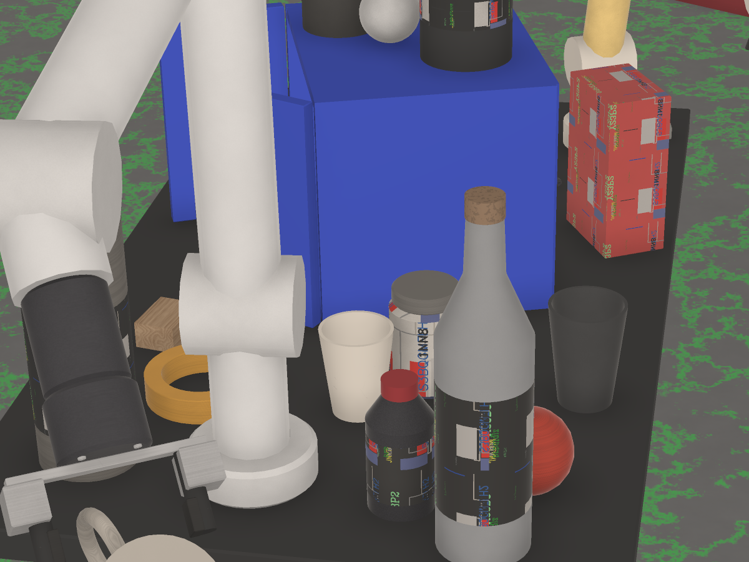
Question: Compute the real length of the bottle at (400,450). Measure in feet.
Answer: 0.4 feet.

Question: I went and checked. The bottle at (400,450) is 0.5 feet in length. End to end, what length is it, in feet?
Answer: 0.5 feet.

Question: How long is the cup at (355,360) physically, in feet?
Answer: 0.4 feet.

